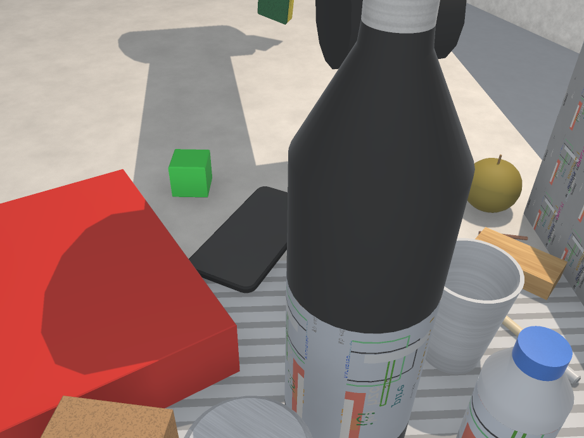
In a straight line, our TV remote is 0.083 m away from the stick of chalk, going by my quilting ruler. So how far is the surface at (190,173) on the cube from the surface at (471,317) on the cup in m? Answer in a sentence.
I get 0.35 m.

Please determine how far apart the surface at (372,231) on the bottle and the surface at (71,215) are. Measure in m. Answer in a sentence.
It comes to 0.363 m.

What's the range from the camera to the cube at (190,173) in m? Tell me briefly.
Depth: 0.609 m.

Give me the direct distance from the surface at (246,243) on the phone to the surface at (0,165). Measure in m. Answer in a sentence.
That's roughly 0.35 m.

